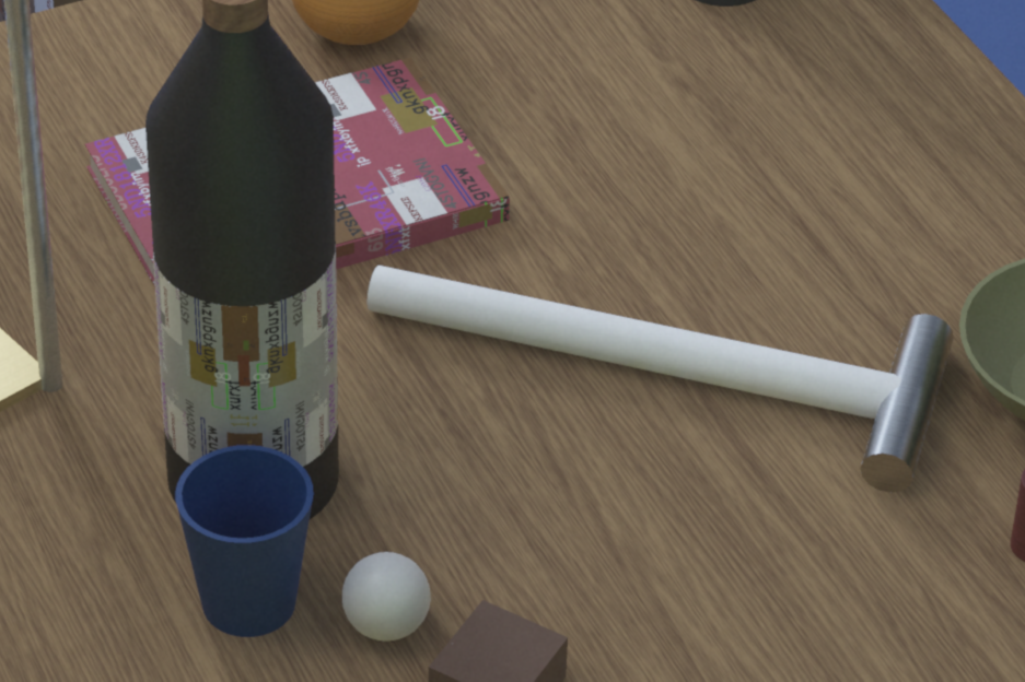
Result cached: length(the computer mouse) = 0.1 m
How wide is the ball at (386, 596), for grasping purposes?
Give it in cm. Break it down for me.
Depth ≈ 163.3 cm
Edges: (342, 596), (429, 596)
Apparent size = 429 − 342 = 87 px
Focal length ≈ 3400 px
Physical size = depth × apparent size / focal length = 163.3 × 87 / 3400 = 4.2 cm
